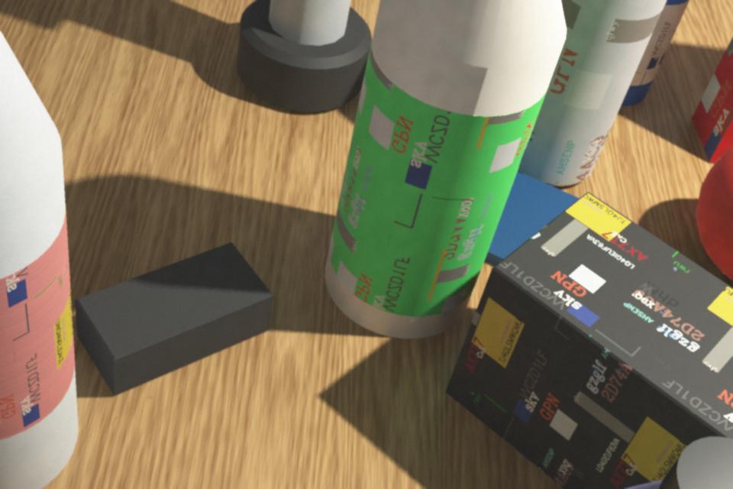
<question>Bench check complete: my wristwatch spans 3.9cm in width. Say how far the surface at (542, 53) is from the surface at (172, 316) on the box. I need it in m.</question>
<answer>0.172m</answer>
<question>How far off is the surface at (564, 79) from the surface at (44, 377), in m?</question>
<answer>0.277m</answer>
